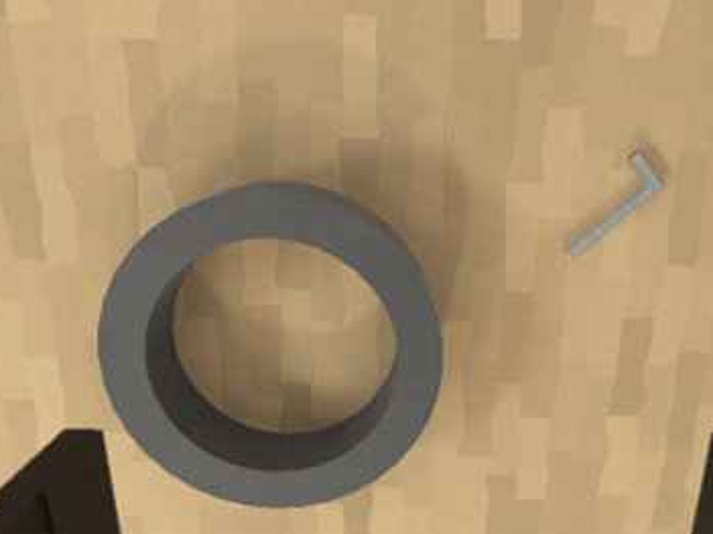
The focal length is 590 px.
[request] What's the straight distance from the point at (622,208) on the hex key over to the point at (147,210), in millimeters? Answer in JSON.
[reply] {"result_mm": 152}
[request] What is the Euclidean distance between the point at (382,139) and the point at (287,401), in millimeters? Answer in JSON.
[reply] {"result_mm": 96}
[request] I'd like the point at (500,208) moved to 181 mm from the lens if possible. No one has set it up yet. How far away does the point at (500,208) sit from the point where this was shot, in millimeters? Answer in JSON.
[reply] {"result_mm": 189}
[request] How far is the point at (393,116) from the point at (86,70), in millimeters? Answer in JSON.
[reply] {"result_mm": 92}
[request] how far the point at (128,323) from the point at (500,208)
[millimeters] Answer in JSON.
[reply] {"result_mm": 119}
